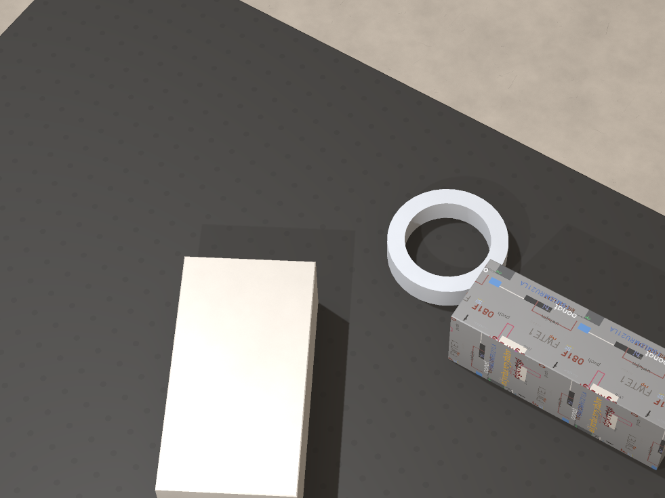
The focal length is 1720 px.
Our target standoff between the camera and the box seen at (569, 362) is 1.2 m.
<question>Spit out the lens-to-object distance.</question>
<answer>1.39 m</answer>
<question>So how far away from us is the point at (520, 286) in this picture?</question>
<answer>1.43 m</answer>
